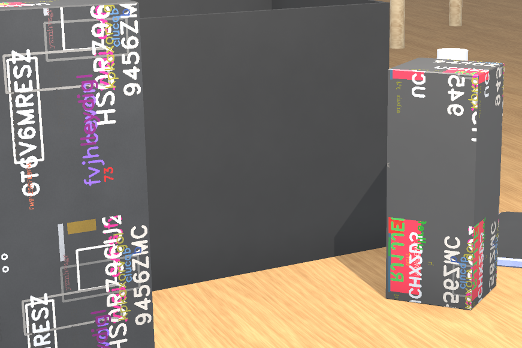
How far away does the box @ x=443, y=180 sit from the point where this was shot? About 0.989 metres
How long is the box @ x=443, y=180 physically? About 0.193 metres
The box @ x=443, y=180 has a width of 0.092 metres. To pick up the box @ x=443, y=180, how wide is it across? 0.092 metres
